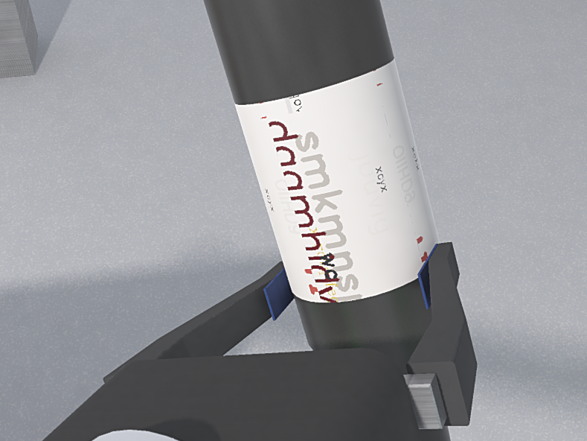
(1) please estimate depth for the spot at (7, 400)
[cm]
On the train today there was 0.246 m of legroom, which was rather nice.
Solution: approximately 155.4 cm
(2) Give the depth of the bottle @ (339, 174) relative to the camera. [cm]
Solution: approximately 26.7 cm
